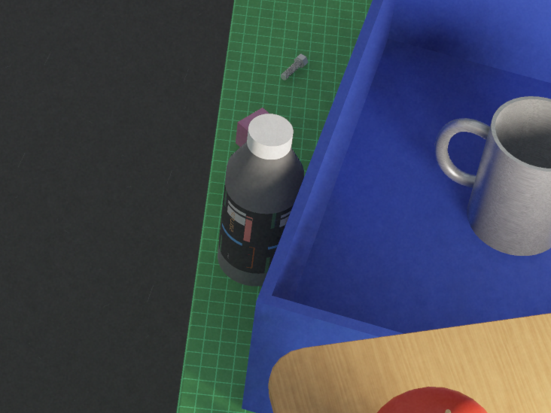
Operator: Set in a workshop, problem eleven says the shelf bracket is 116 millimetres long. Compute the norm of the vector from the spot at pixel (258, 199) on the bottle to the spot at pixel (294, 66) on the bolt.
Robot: Approximately 242 millimetres
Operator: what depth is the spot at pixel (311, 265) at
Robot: Approximately 1113 millimetres
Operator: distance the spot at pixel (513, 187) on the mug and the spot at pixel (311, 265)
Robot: Approximately 158 millimetres
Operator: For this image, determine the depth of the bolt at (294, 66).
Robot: Approximately 1243 millimetres
